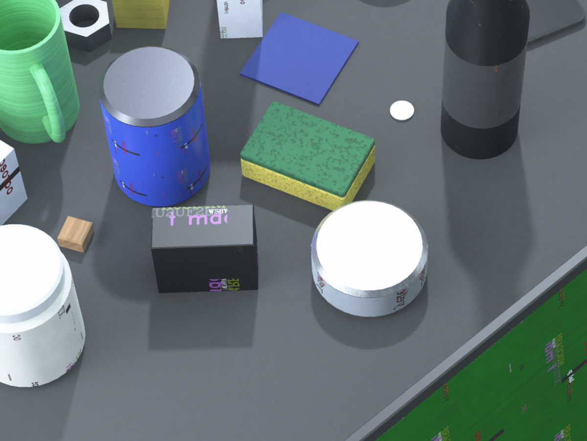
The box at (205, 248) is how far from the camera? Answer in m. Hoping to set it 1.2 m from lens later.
~1.339 m
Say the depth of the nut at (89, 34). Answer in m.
~1.503 m
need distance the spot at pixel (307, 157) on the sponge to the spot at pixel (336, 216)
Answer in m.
~0.062 m
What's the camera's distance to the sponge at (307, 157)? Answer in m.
~1.417 m
